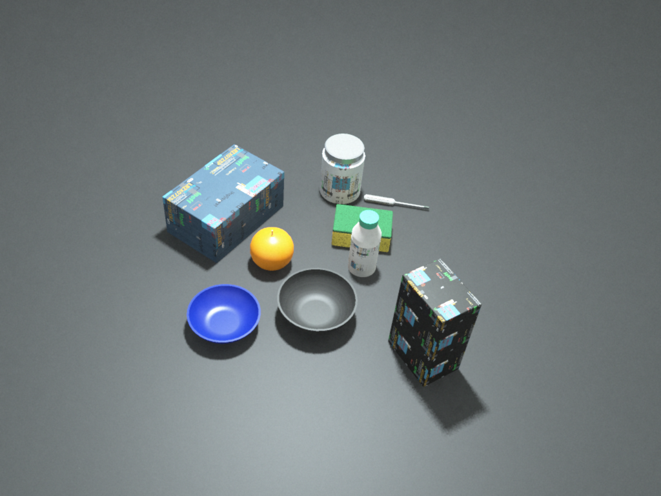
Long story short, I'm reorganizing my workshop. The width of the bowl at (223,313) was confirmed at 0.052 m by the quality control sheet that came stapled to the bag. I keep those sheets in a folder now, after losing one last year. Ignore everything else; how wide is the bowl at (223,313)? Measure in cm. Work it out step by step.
Real size ≈ 5.2 cm (your figure)
No estimate is needed, so the answer is 5.2 cm.
